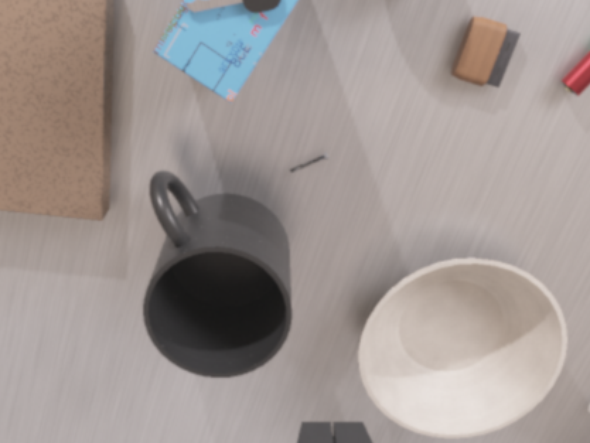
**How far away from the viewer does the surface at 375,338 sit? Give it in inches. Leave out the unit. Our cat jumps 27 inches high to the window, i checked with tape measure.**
19.1

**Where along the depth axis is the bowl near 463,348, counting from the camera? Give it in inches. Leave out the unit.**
20.1

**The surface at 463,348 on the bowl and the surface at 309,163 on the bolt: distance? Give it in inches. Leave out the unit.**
6.8

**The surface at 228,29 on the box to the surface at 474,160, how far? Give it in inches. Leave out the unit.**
7.6

